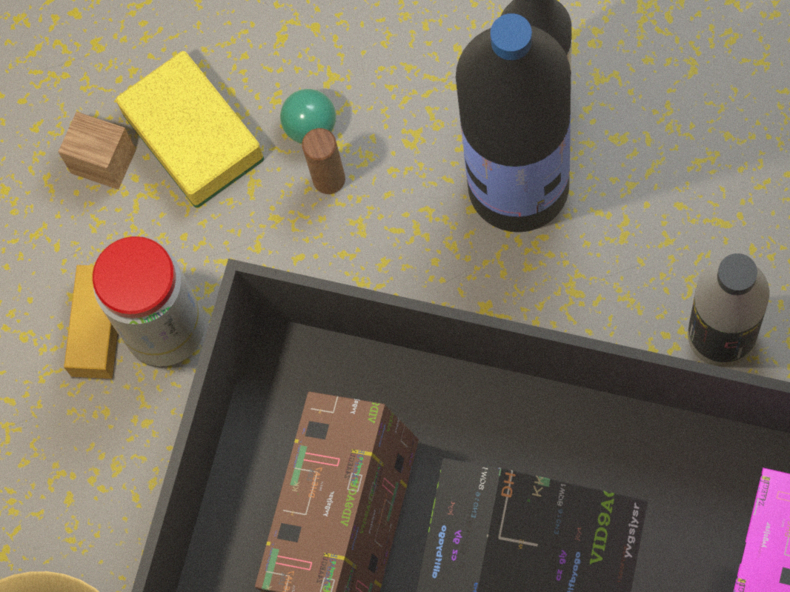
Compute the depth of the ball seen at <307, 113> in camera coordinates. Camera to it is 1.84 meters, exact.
1.84 meters

